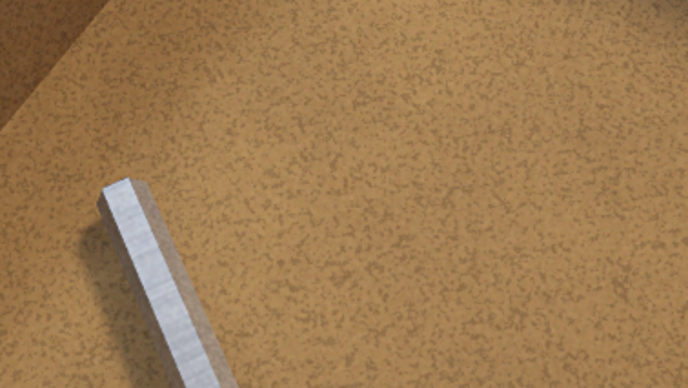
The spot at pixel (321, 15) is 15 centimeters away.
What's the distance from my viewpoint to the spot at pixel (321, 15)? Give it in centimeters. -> 15
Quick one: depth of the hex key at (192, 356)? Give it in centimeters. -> 12
